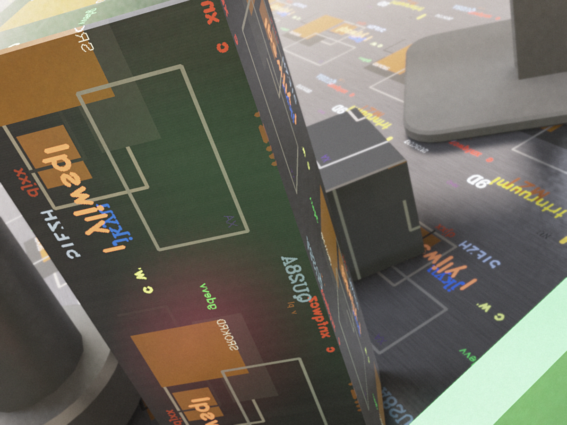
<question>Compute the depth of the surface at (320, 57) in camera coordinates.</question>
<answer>61.1 centimeters.</answer>
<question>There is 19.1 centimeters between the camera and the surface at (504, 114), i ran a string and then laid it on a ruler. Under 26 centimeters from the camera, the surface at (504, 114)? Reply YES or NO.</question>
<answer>YES.</answer>
